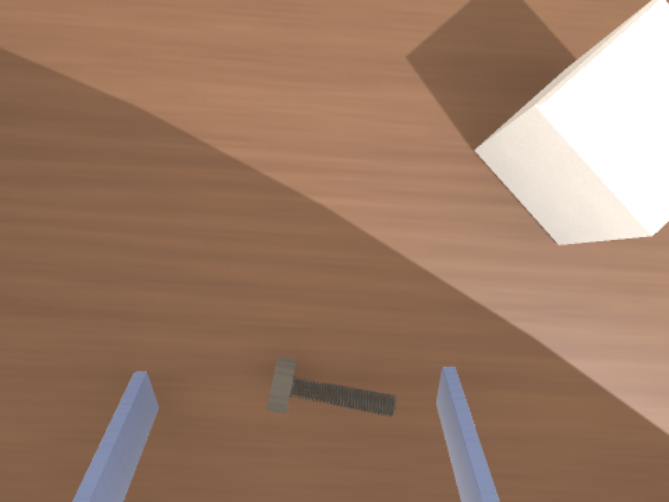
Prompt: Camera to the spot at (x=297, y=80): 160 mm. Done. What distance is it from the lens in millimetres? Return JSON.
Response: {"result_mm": 160}

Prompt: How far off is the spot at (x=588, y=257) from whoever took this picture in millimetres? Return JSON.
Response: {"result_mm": 162}

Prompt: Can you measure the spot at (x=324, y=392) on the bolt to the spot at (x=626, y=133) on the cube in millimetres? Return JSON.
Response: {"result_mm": 116}

